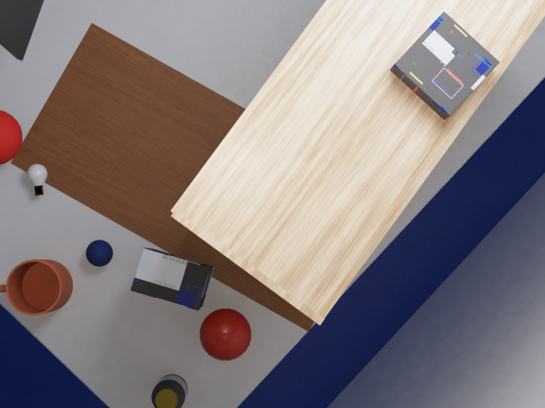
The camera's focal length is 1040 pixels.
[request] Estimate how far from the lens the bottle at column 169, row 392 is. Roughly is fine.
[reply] 143cm
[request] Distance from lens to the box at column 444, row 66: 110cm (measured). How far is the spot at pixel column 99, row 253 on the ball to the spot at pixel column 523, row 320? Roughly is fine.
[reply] 66cm
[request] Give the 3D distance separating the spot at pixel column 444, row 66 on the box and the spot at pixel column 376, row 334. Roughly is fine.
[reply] 145cm
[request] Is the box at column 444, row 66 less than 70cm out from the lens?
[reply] no
